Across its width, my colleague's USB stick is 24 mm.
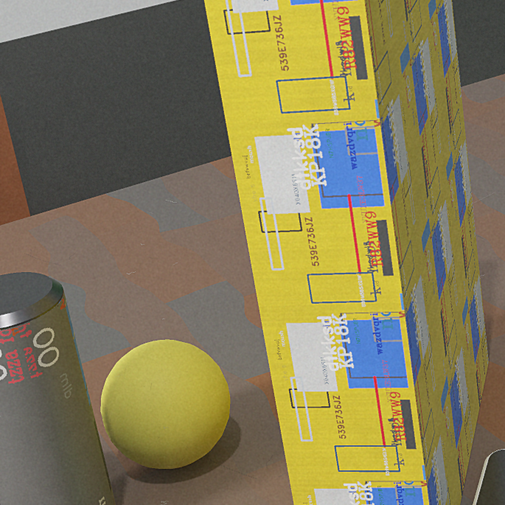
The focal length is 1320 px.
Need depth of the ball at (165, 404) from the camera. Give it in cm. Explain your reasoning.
Physical size ≈ 6.5 cm
Endpoints: (101, 404), (229, 404)
Size in the image = 229 - 101 = 128 px
Depth = focal length × physical size / size in the image = 1320 × 6.5 / 128 = 67.0 cm
